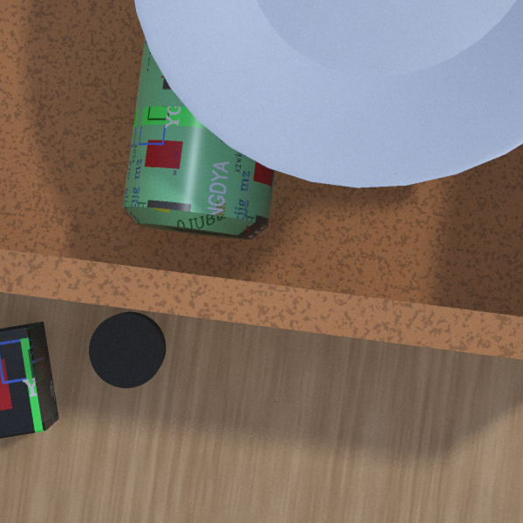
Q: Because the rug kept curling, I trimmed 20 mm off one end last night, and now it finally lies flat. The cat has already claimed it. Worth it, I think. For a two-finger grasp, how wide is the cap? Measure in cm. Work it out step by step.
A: Distance from the camera ≈ 40.1 cm
Opposite edges: (100, 377), (154, 322)
Span in the image = sqrt((154 - 100)^2 + (377 - 322)^2) = 77 px
Focal length ≈ 930 px
Physical span = distance from the camera * span in the image / focal length = 40.1 * 77 / 930 = 3.3 cm
